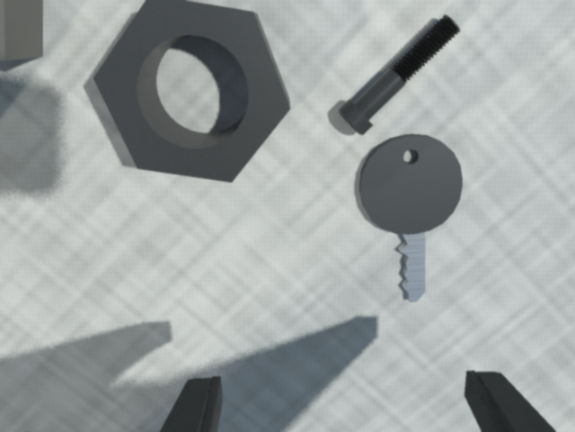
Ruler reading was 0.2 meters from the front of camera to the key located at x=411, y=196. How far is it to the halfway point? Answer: 0.1 meters.
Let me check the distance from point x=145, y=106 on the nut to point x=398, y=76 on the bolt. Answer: 0.082 meters.
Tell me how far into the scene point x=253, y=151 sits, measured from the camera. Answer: 0.171 meters.
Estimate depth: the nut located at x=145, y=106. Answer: 0.172 meters.
